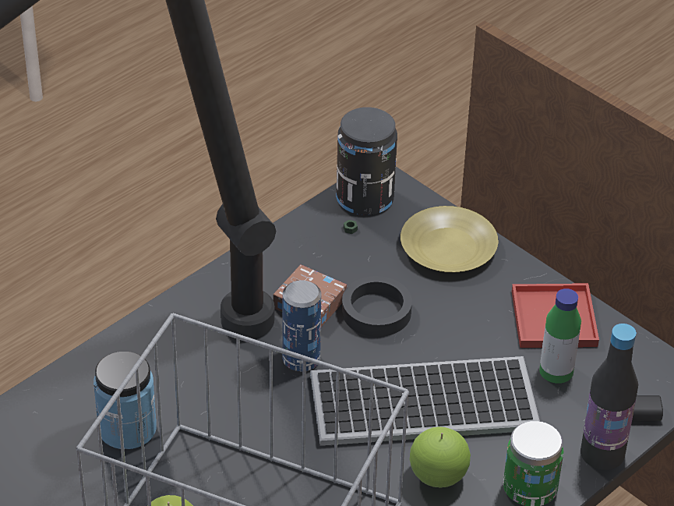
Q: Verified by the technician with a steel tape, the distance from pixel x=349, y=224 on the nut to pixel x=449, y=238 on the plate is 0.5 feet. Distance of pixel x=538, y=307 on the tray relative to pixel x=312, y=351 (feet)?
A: 1.2 feet
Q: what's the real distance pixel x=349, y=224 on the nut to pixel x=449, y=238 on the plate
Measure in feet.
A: I'll go with the given 0.5 feet.
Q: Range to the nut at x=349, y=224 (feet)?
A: Depth: 9.3 feet.
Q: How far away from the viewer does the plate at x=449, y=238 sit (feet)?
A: Depth: 9.2 feet.
